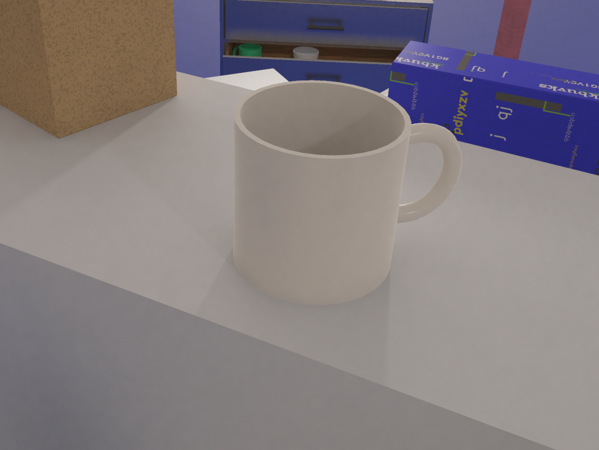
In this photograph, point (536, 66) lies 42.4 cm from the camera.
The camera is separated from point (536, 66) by 42.4 cm.
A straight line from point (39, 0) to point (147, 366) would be 16.4 cm long.
